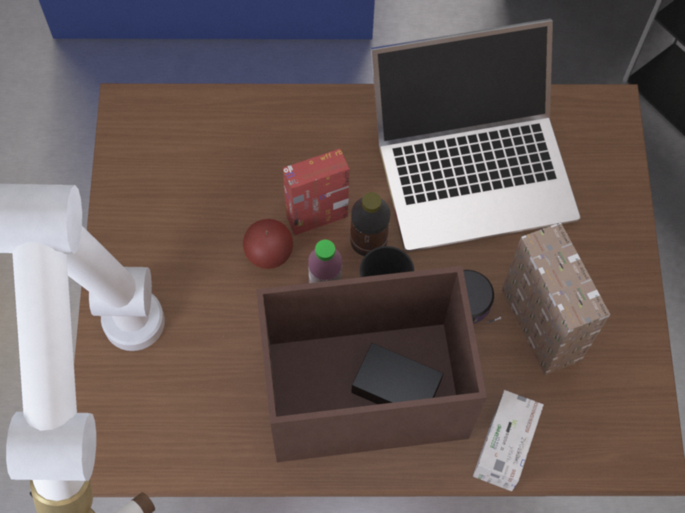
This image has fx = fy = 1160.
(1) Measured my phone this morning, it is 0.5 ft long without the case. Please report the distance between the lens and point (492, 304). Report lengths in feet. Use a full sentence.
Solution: Along the camera's viewing axis, point (492, 304) is 6.1 ft out.
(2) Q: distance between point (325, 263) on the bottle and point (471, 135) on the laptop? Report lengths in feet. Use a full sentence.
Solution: Measured in 3D, the distance from point (325, 263) on the bottle to point (471, 135) on the laptop is 1.3 ft.
